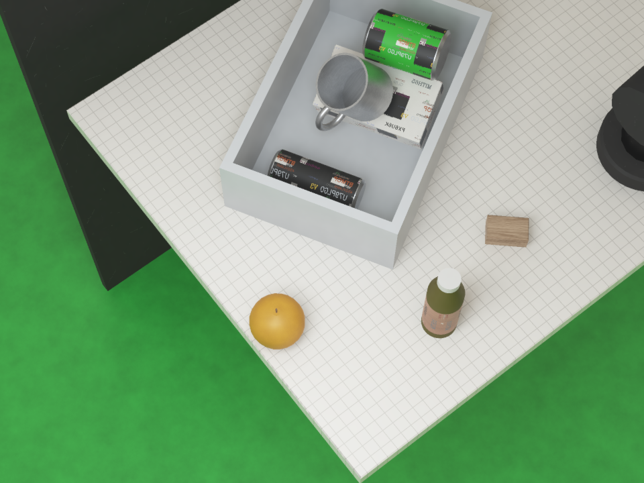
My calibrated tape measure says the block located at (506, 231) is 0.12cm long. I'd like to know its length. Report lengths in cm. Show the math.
0.12cm can't be right, so I'll go by the picture.
Depth ≈ 187.8 cm
Opposite edges: (485, 229), (528, 232)
Span in the image = √((528 − 485)² + (232 − 229)²) = 43 px
Focal length ≈ 1330 px
Real span = depth × span in the image ÷ focal length = 187.8 × 43 ÷ 1330 = 6.1 cm
